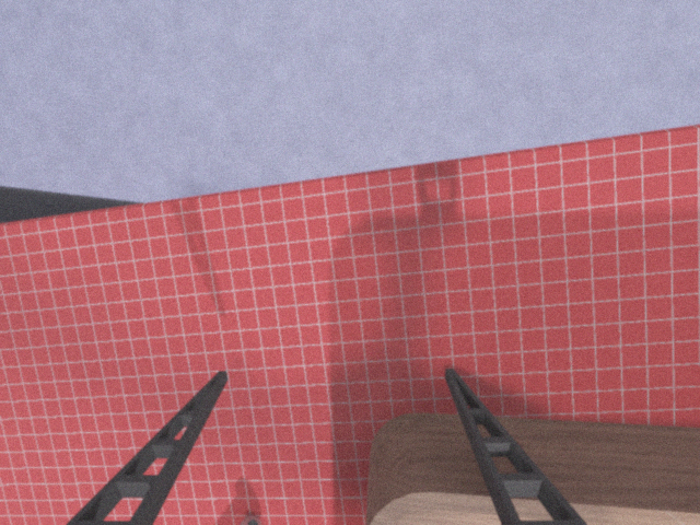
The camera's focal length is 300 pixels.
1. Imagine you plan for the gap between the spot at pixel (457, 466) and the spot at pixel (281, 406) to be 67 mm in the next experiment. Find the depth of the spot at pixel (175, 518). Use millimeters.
175
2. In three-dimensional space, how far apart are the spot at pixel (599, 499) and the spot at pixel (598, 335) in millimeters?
67
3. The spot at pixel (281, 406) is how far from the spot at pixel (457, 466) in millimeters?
90
